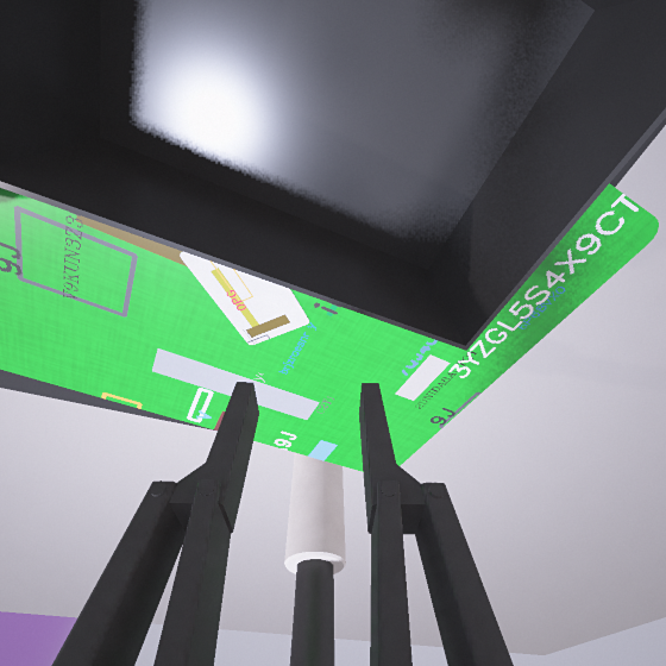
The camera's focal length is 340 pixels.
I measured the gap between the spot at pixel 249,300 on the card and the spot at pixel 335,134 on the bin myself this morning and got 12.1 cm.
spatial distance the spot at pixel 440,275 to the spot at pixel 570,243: 9.2 cm
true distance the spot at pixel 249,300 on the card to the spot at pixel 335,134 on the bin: 12.1 cm
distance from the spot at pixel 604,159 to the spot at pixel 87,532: 289.1 cm
